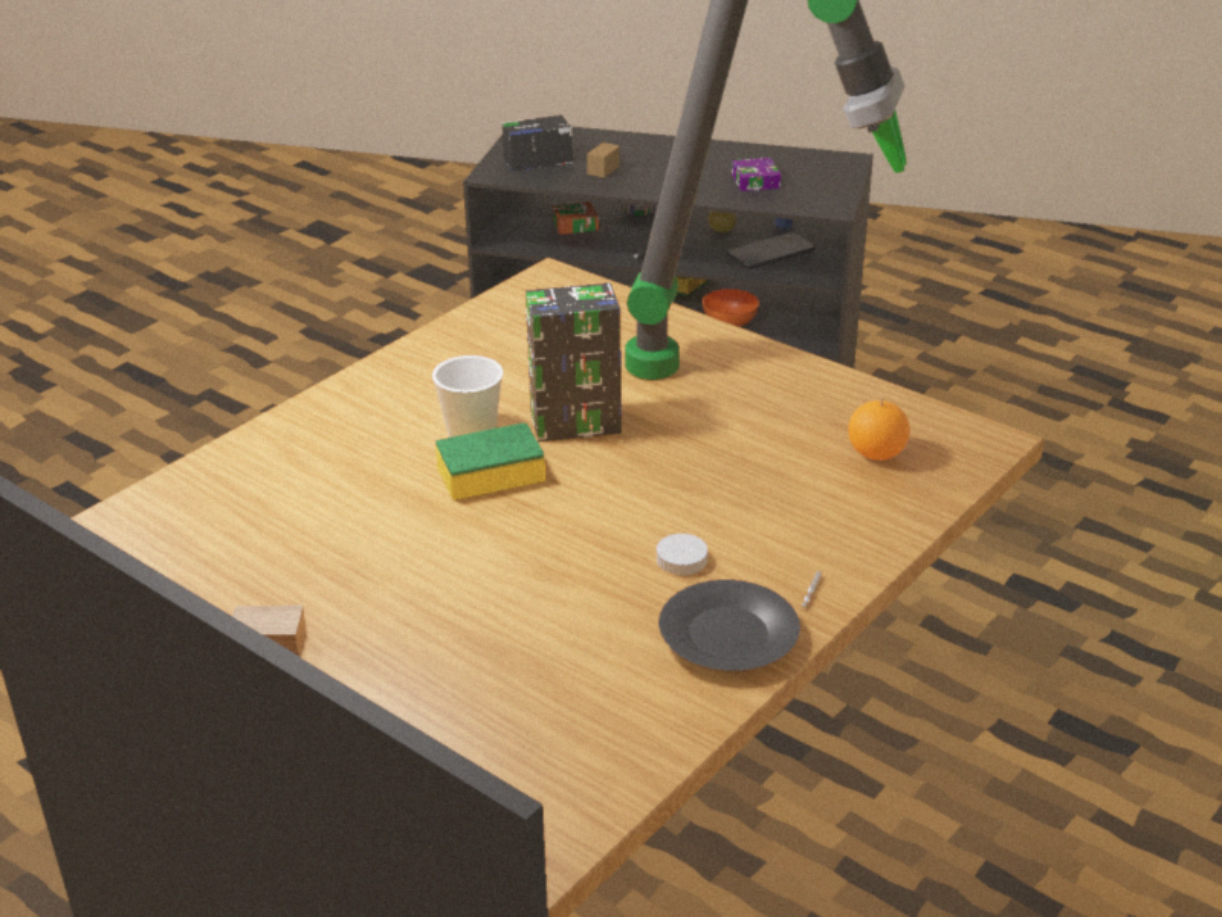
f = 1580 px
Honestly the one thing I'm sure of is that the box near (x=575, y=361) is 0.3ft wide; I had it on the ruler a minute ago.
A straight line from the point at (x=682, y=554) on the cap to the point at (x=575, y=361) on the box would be 0.8ft long.
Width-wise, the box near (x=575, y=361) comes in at 0.3ft.
